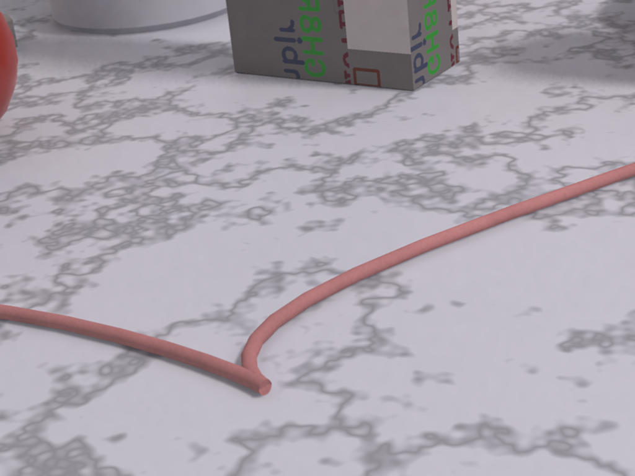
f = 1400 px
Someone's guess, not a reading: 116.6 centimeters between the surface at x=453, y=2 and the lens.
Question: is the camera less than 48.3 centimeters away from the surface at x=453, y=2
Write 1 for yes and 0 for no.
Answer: 0

